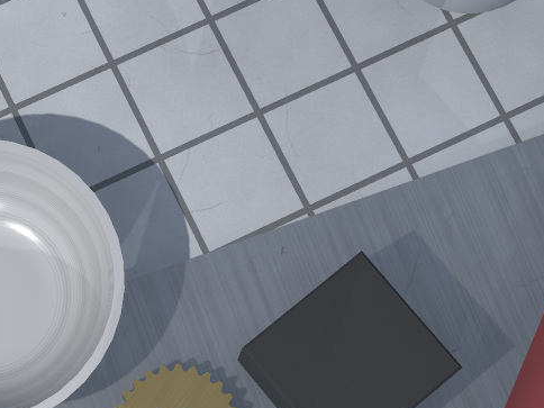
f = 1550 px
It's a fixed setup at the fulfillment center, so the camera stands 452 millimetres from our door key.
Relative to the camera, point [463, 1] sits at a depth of 497 millimetres.
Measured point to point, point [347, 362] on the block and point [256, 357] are 26 millimetres apart.
